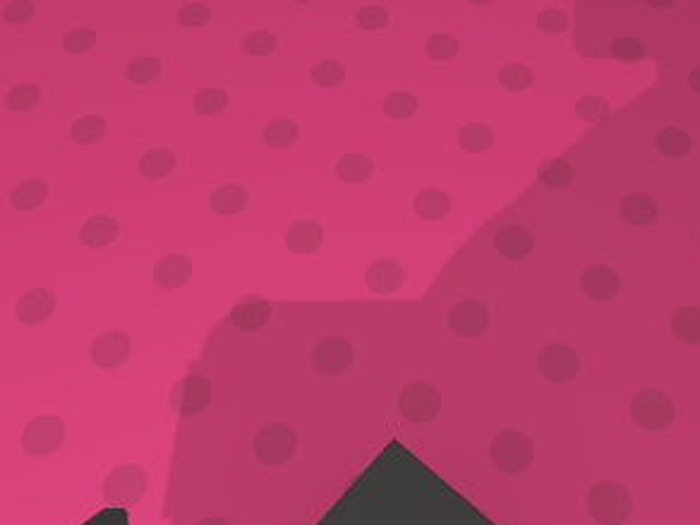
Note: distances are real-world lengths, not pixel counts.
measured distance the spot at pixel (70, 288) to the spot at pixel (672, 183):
15.3cm
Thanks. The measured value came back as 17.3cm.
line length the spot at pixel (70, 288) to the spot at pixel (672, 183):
17.3cm
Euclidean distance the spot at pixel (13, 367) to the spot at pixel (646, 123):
19.1cm
